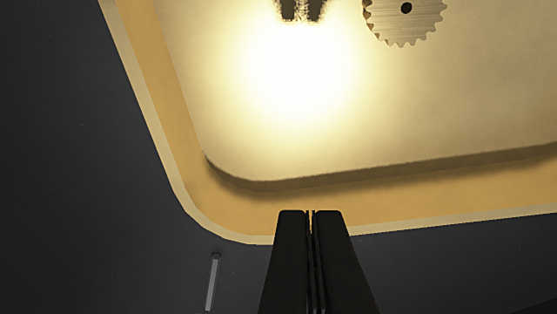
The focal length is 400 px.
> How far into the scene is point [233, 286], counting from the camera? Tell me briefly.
It's roughly 35.4 cm from the lens.
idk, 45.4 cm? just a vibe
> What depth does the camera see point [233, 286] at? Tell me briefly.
Looks like 35.4 cm.
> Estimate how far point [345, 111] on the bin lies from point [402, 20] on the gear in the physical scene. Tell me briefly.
About 6.7 cm.
